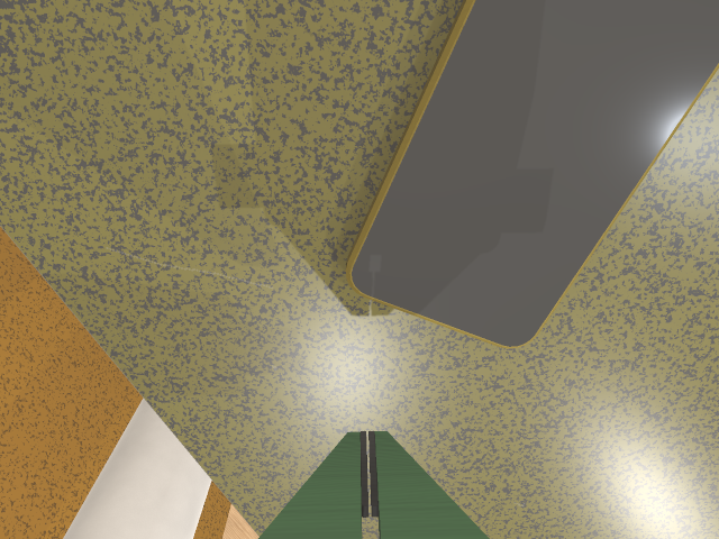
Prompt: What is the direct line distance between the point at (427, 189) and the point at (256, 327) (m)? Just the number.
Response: 0.08

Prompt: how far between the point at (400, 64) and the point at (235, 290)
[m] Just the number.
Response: 0.092

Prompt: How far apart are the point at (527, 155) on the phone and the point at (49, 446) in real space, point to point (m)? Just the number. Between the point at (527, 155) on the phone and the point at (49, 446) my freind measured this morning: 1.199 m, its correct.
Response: 1.199

